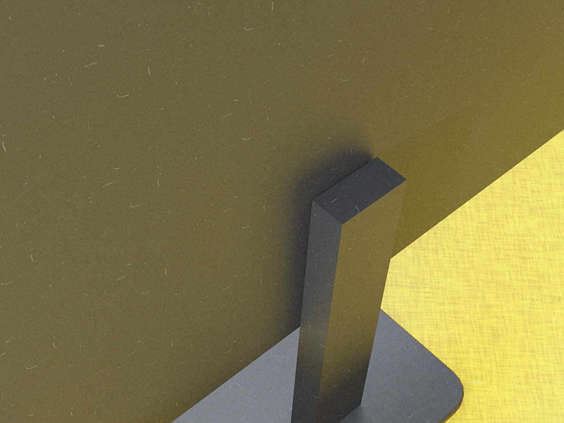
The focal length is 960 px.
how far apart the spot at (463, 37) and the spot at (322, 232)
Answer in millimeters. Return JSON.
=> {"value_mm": 145}
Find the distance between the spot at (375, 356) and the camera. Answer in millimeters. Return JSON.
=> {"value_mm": 814}
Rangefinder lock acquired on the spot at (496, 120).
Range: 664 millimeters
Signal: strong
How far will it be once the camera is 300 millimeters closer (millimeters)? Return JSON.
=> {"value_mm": 364}
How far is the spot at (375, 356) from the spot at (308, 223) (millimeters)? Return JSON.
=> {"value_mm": 255}
